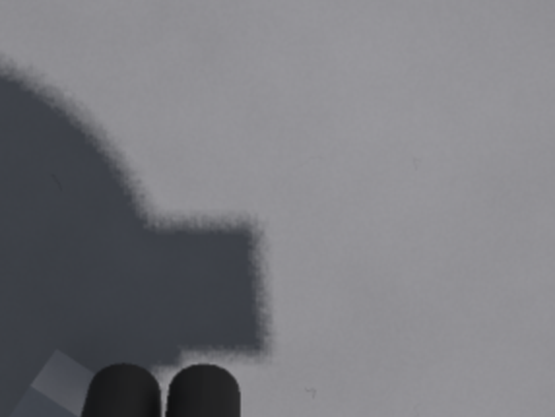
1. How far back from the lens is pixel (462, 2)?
approximately 0.149 metres
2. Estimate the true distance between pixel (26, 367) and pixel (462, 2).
approximately 0.109 metres
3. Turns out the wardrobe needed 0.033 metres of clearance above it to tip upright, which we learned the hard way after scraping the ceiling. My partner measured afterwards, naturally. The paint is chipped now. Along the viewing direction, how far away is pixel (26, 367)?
approximately 0.154 metres
